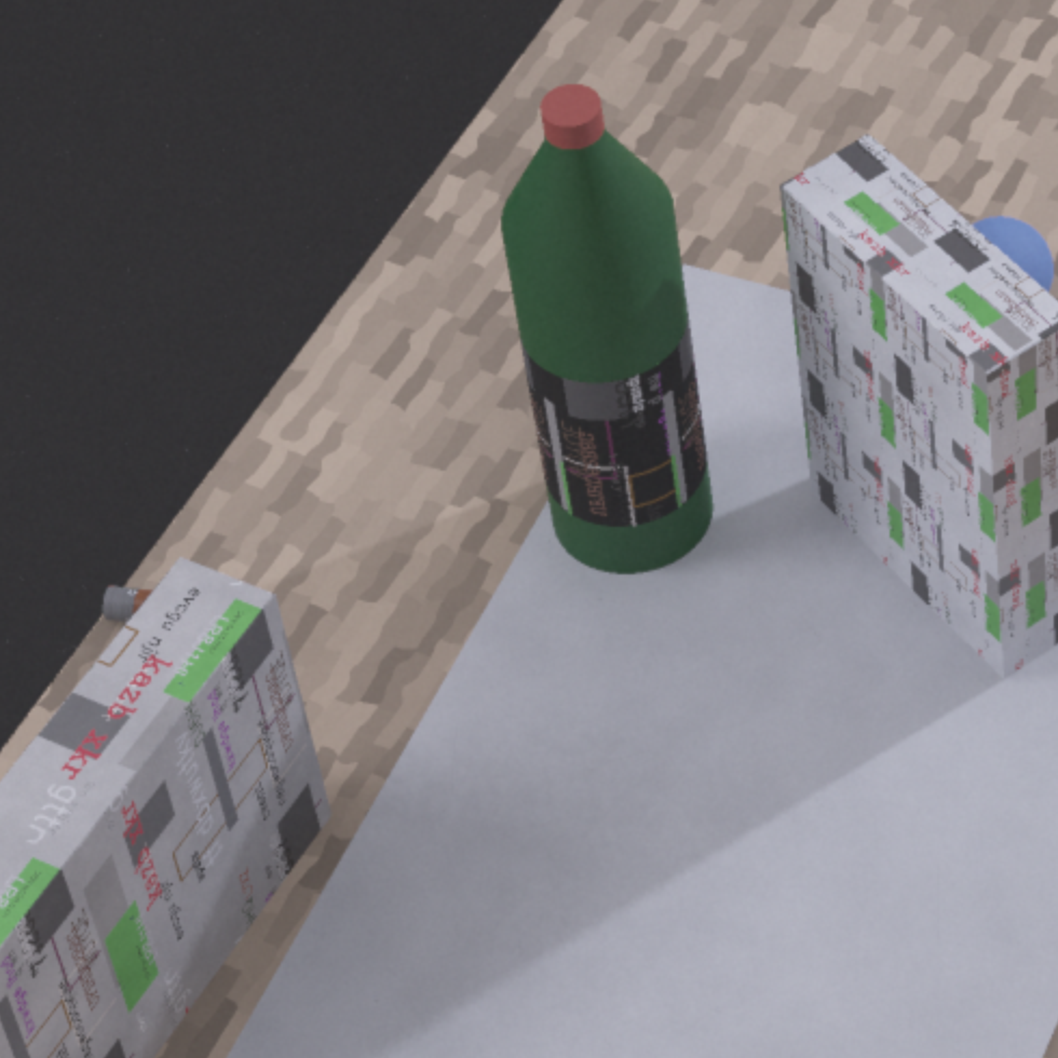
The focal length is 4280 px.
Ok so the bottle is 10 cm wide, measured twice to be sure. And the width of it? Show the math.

Physical size ≈ 10.0 cm, as given
Answer: 10.0 cm
